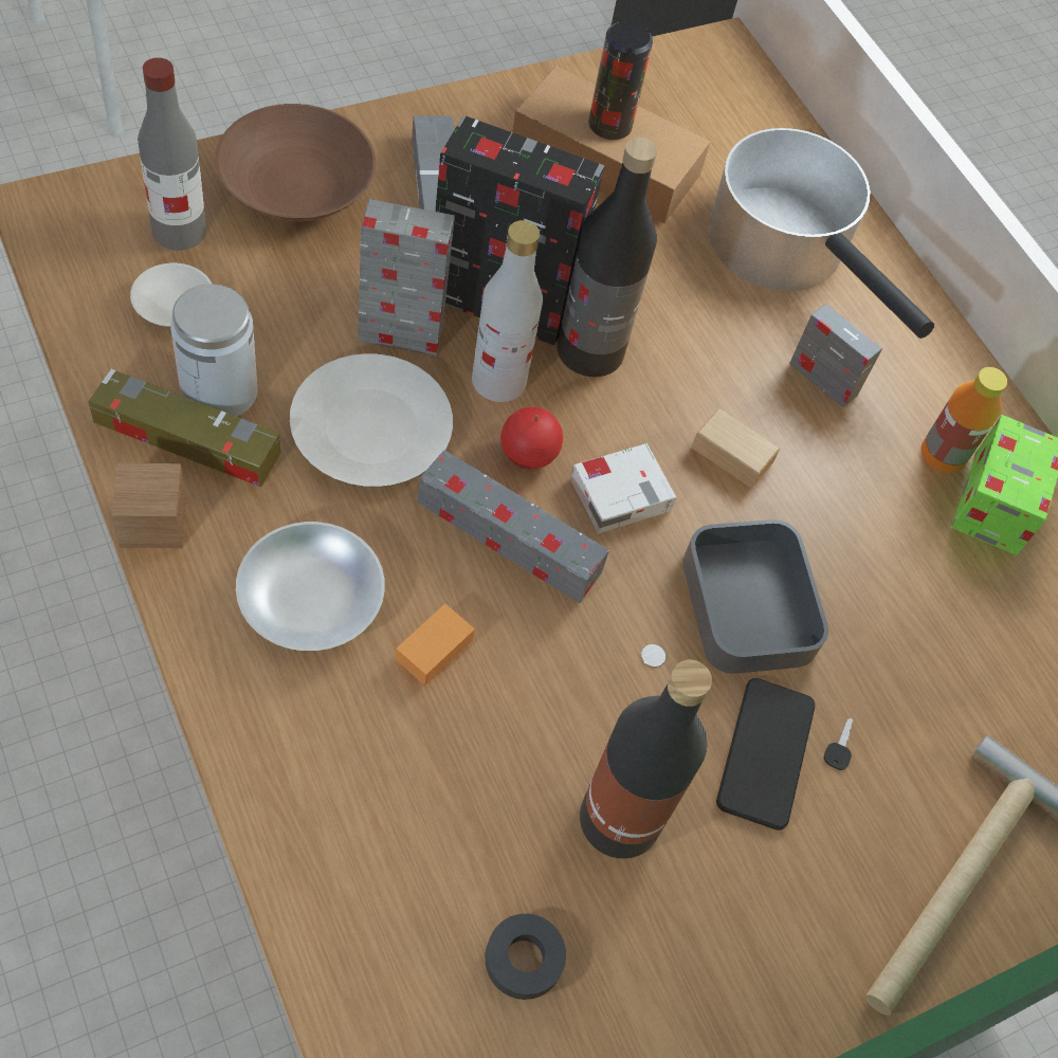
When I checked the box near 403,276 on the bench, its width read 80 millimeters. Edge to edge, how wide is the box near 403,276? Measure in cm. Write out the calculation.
True size = 8.0 cm (as stated)
Answer: 8.0 cm
